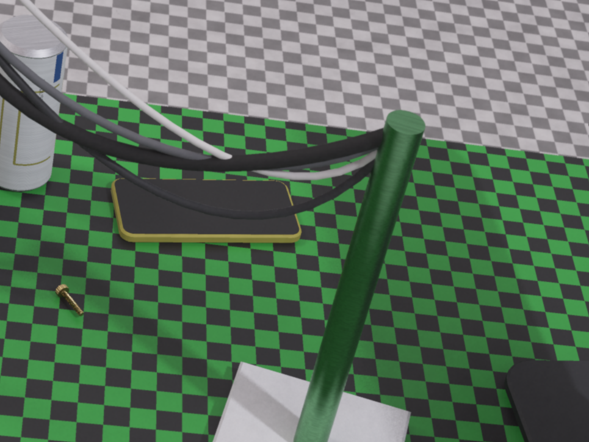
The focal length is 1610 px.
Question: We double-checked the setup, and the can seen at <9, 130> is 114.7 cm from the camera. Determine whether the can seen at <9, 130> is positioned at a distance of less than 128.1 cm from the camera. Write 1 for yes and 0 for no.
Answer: 1

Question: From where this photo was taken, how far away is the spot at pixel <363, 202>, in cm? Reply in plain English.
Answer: The camera is 90.4 cm from the spot at pixel <363, 202>.

